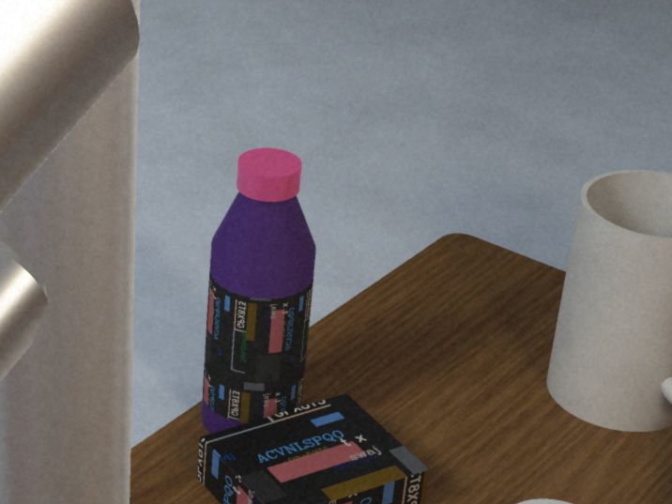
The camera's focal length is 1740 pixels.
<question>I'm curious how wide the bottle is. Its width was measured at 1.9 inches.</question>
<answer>1.9 inches.</answer>
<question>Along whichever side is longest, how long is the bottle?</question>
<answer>5.3 inches.</answer>
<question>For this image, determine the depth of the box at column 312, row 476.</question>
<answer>31.4 inches.</answer>
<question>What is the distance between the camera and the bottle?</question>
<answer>32 inches.</answer>
